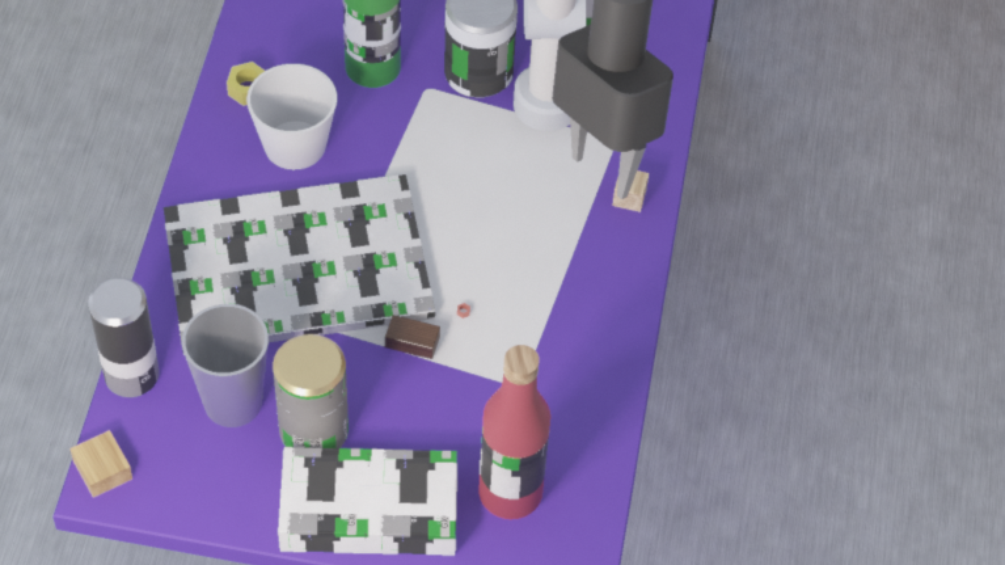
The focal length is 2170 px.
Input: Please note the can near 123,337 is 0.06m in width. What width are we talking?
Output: 0.06m
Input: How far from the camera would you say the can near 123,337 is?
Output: 2.38m
